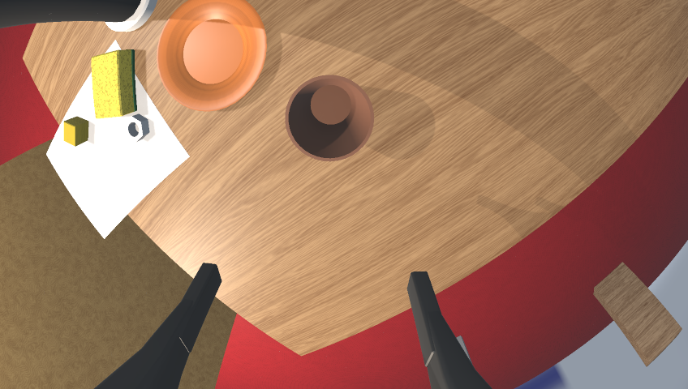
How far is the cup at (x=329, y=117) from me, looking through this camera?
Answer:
0.316 metres
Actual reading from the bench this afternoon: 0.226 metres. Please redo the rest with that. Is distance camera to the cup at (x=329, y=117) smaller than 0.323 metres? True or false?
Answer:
True
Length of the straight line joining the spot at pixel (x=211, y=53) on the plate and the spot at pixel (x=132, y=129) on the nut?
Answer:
0.114 metres
